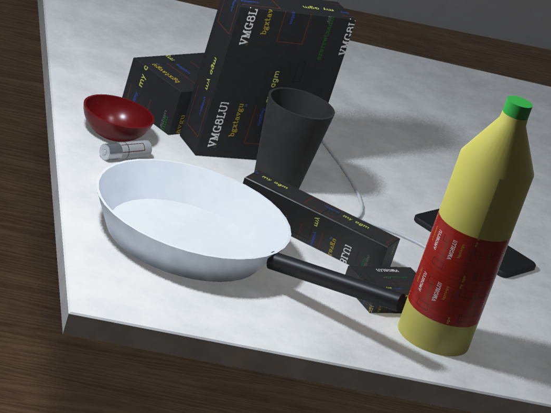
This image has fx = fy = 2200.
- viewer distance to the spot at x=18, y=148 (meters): 4.2
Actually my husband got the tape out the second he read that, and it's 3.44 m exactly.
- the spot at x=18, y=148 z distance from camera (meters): 3.44
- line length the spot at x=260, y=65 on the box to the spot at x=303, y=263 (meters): 0.31
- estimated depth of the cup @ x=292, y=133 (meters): 2.28
